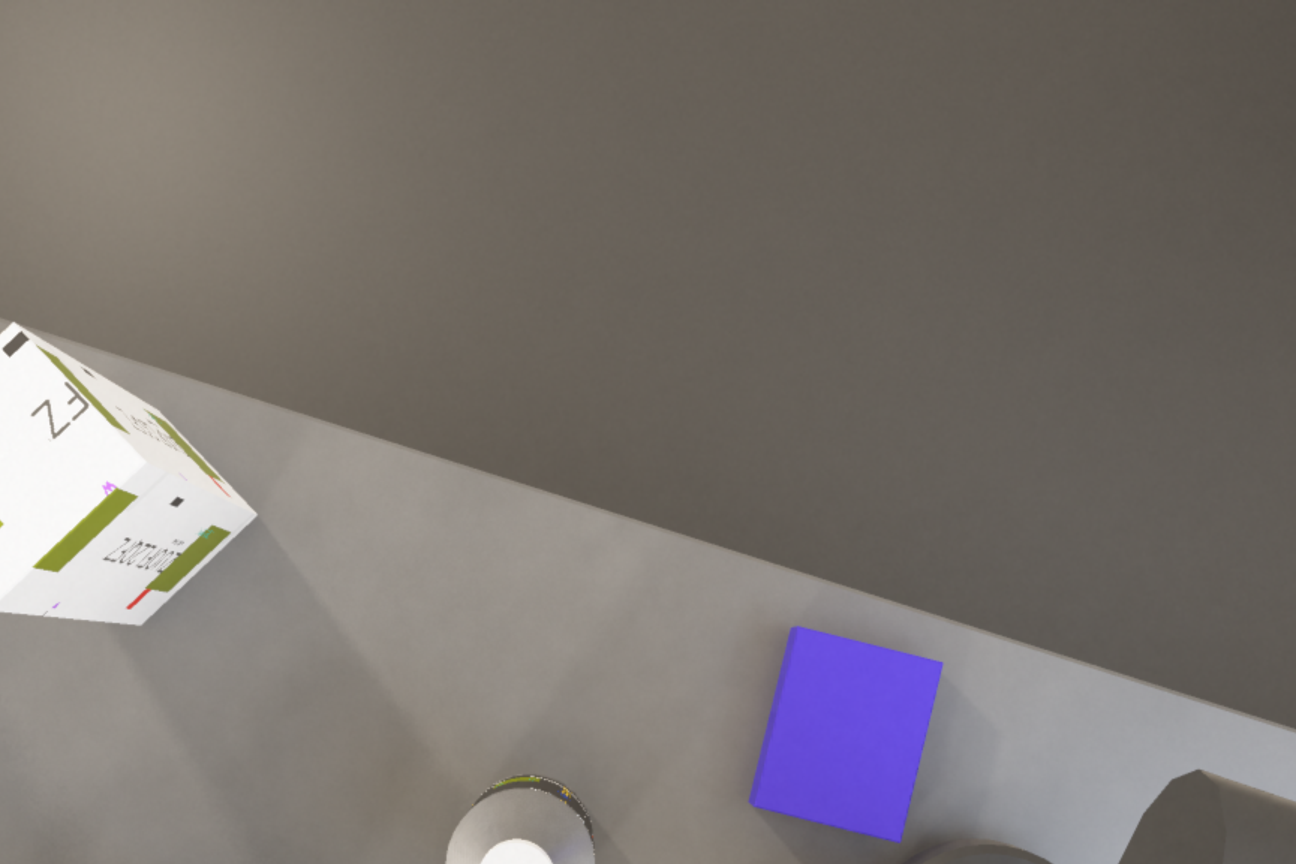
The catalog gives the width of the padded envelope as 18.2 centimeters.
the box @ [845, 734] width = 7.3 centimeters
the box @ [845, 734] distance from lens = 80.7 centimeters
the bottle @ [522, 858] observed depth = 65.9 centimeters
